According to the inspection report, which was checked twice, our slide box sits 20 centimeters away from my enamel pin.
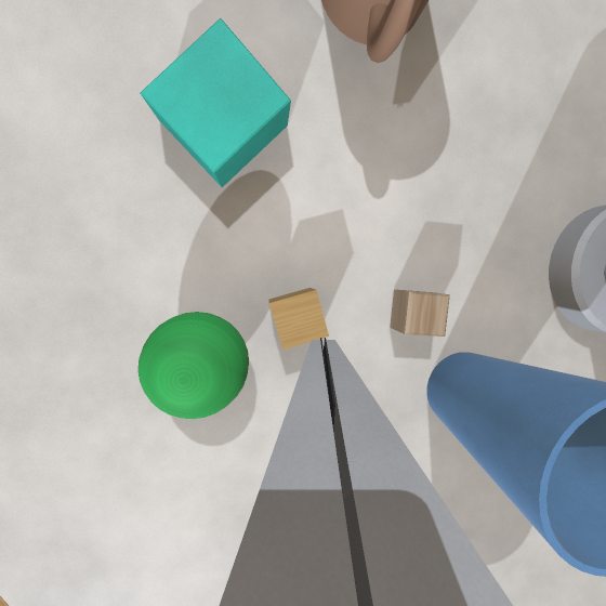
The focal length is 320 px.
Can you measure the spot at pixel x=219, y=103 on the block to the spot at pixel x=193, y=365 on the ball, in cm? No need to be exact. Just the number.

13

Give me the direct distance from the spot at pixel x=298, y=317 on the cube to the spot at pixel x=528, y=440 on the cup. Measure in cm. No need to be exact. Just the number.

12

